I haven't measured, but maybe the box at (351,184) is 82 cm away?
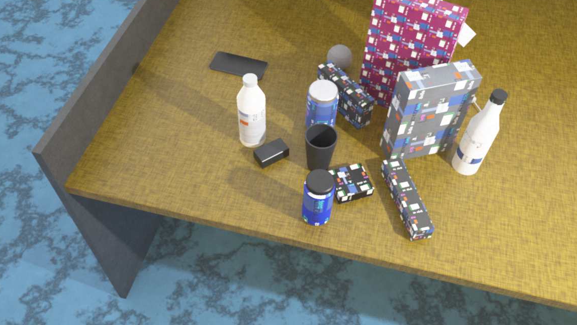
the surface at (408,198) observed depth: 107.5 cm
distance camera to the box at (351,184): 110.8 cm
